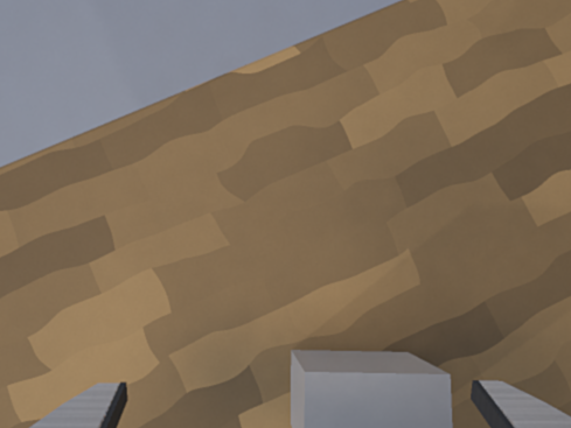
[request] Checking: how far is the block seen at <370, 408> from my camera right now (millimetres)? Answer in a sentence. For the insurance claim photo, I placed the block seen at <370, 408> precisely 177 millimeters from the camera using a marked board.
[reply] The scene depth at the block seen at <370, 408> is 177 millimeters.
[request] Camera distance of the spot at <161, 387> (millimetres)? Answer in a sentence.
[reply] The camera is separated from the spot at <161, 387> by 211 millimeters.
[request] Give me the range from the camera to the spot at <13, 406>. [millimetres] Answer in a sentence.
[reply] The depth of the spot at <13, 406> is 204 millimeters.
